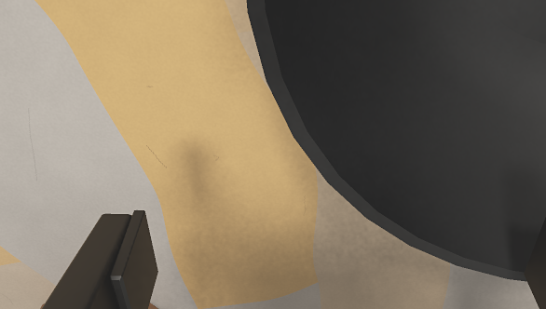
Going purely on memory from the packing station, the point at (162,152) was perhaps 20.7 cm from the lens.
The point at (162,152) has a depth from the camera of 16 cm.
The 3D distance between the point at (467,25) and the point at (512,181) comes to 4 cm.
